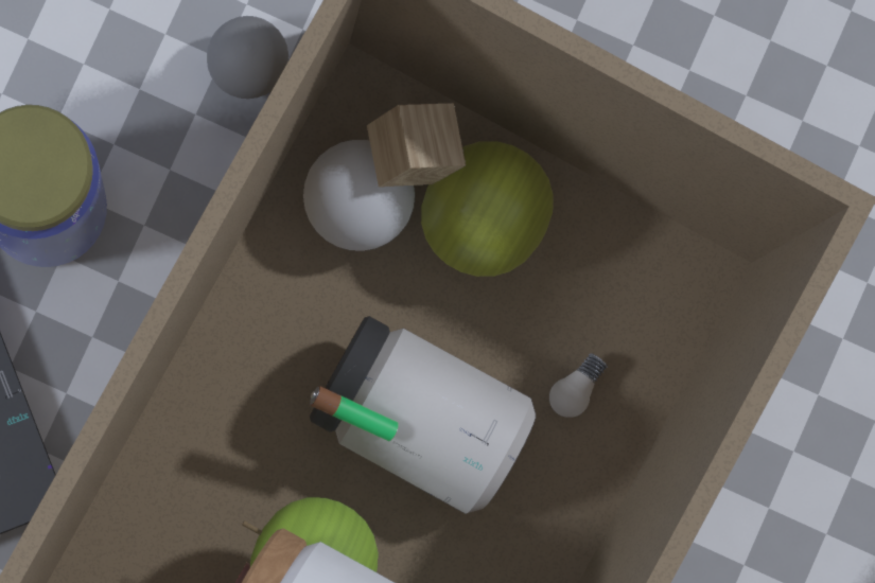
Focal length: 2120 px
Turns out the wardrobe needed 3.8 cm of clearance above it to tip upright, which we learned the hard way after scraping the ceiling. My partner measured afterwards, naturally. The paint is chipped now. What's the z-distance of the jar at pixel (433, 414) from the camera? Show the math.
Real size: about 6.6 cm
Opposite edges: (392, 473), (456, 357)
Apparent size = sqrt((456 - 392)^2 + (473 - 357)^2) = 132 px
Depth = focal length * real size / apparent size = 2120 * 6.6 / 132 = 106.0 cm
